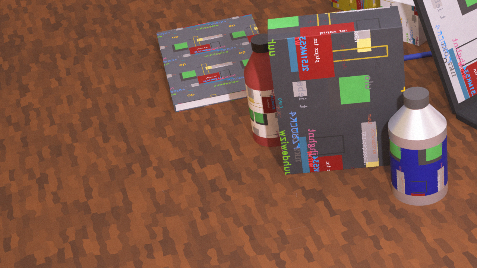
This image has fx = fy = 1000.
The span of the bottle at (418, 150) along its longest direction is 15.1 cm.
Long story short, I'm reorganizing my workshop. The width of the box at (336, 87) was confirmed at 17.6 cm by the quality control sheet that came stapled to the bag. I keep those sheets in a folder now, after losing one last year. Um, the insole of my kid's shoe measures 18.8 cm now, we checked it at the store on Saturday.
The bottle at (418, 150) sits 128.5 cm from the camera.
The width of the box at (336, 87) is 17.6 cm.
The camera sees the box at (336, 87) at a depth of 134.7 cm.
